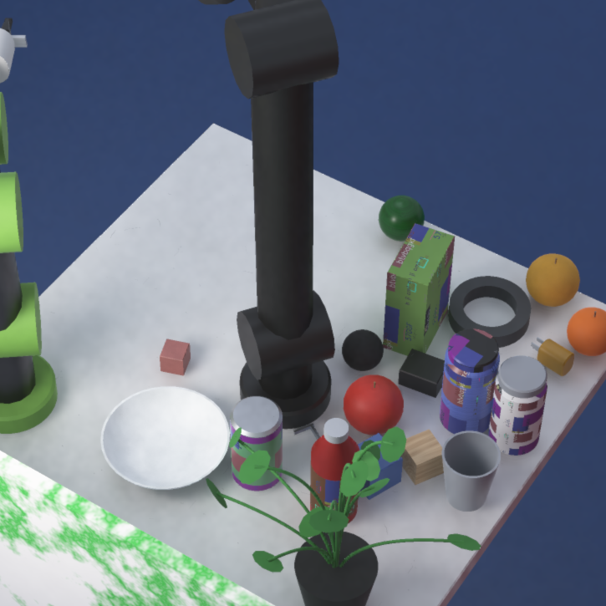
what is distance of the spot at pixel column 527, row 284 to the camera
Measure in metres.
Roughly 2.63 m.
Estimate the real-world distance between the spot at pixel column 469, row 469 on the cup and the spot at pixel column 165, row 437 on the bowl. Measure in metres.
0.4 m or so.
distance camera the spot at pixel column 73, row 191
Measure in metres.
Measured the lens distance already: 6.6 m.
According to the information above, 6.6 m.
